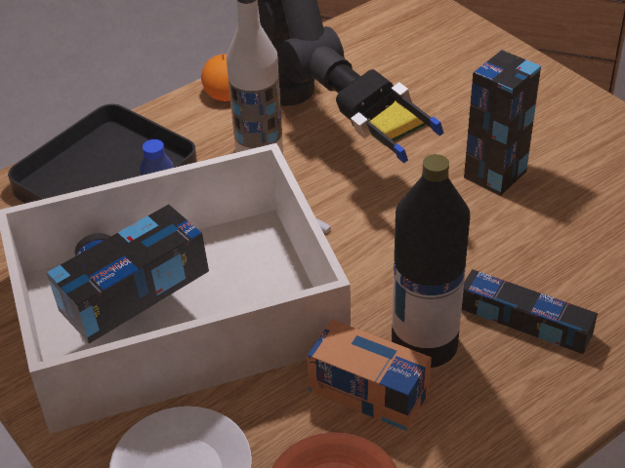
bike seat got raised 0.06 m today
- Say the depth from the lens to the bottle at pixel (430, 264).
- 1.29 m
